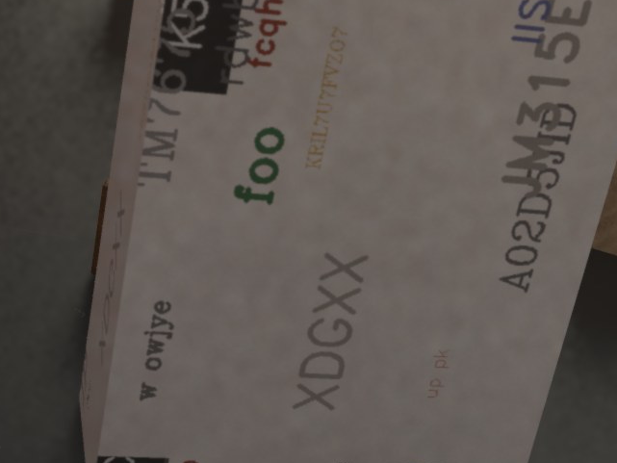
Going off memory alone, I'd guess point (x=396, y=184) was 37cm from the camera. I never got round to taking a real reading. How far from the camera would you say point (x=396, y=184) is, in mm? 301
